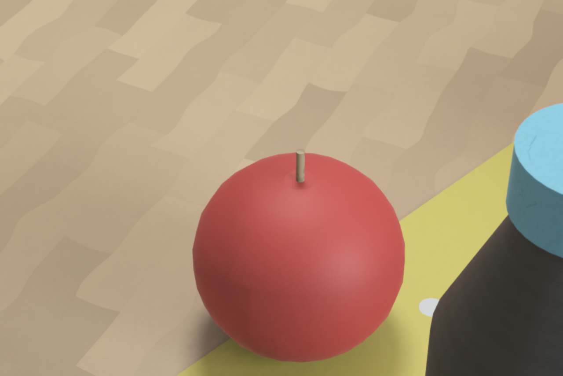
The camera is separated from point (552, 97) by 50.3 cm.
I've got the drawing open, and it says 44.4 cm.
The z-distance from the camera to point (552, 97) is 44.4 cm.
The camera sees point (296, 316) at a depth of 31.4 cm.
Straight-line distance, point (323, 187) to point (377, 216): 1.5 cm.
